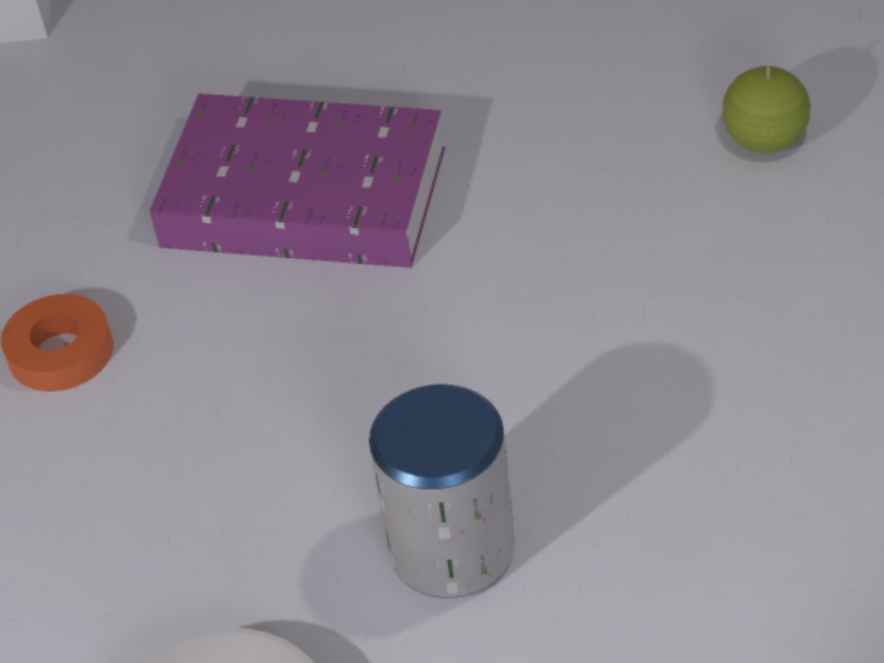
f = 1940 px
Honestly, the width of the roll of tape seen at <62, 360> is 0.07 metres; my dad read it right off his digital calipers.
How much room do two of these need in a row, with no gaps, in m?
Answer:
Going by the figure you gave, it's 0.14 metres.
